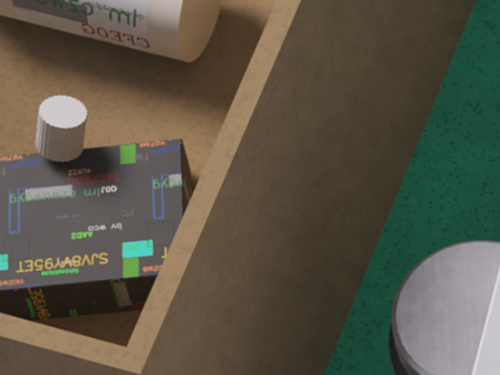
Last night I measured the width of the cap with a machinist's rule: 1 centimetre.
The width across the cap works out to 1 centimetre.
